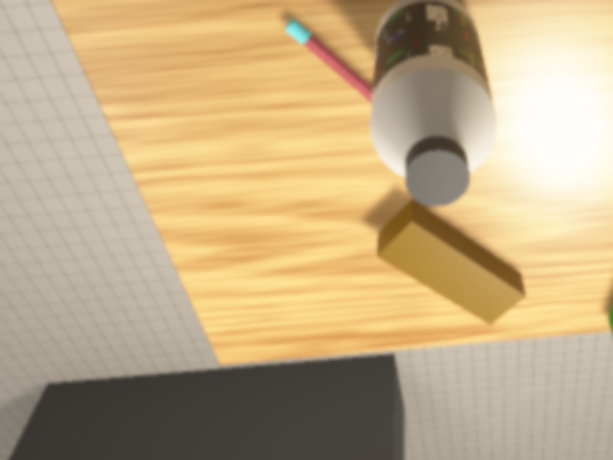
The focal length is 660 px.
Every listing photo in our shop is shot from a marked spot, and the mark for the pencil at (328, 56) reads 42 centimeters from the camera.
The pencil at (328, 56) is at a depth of 42 centimeters.
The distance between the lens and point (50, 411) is 173.5 centimeters.
